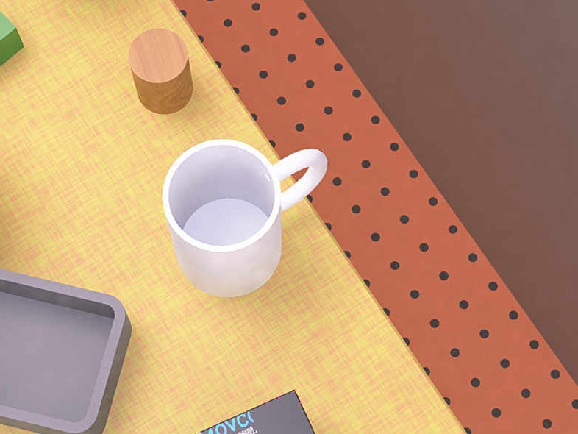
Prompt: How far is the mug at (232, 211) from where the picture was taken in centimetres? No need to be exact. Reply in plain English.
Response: It's 88 cm away.

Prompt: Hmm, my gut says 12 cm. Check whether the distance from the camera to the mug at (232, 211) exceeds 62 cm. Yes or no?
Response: Yes

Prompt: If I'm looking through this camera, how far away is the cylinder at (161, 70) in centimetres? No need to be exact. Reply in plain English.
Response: It's 86 cm away.

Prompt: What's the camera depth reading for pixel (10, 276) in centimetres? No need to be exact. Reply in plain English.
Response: I'd estimate 84 cm.

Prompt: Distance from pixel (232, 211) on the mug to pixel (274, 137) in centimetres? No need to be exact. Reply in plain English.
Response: About 75 cm.

